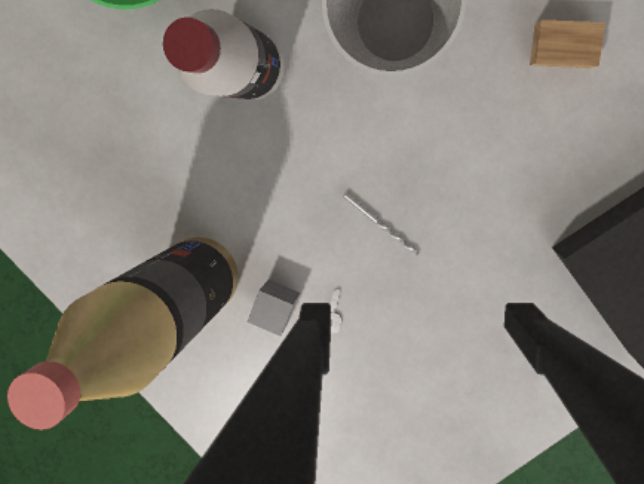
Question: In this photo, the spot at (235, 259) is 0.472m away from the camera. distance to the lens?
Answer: 0.472m.

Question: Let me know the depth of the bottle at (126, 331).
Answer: 0.314m.

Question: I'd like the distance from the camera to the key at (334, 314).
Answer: 0.466m.

